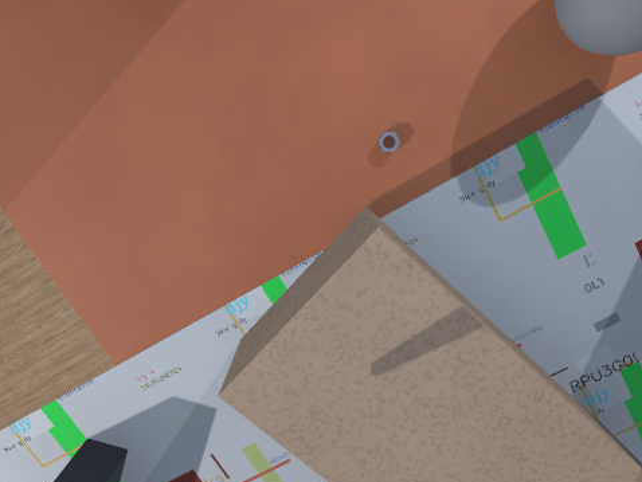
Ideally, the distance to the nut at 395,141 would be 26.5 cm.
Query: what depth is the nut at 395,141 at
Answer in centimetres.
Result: 23.8 cm
